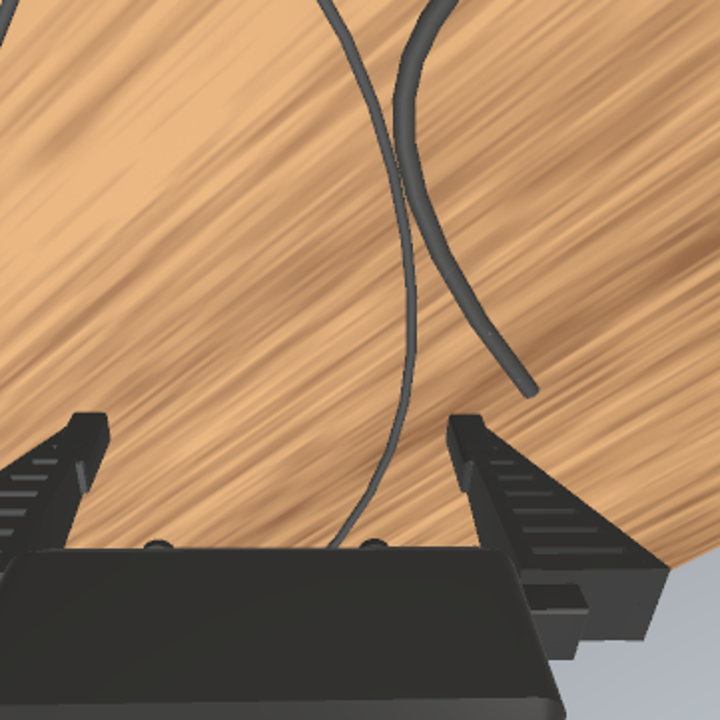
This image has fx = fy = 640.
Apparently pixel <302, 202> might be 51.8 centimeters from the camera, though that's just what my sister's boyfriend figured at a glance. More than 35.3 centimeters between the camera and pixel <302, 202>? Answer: No
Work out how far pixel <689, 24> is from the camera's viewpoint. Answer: About 15.8 centimeters
